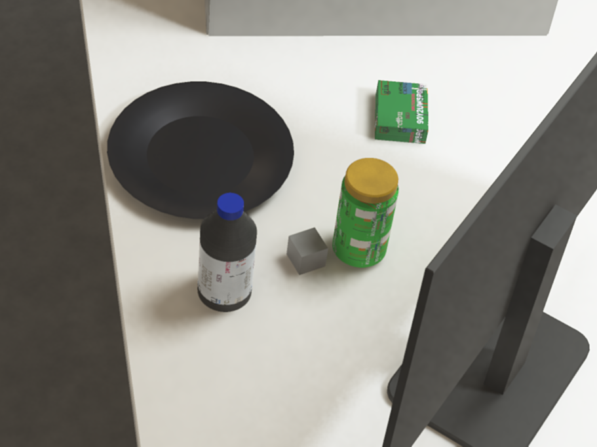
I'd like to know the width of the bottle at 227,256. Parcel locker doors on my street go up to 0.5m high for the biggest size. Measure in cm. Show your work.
Distance ≈ 165.1 cm
Edges: (199, 250), (255, 254)
Size in the image = √((255 - 199)² + (254 - 250)²) = 56 px
Focal length ≈ 1430 px
Actual size = distance · size in the image / focal length = 165.1 · 56 / 1430 = 6.5 cm
